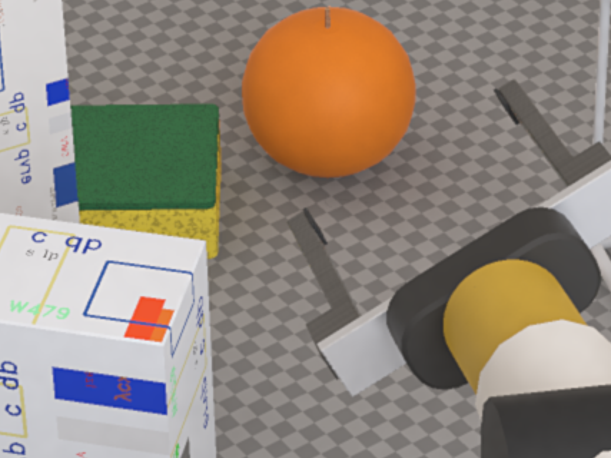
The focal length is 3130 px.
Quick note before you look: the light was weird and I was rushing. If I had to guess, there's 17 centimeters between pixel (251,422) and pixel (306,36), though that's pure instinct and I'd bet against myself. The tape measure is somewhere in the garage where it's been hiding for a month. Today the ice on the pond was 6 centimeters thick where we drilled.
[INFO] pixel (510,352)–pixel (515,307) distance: 3.1 centimeters.
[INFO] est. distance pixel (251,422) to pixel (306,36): 19.9 centimeters.
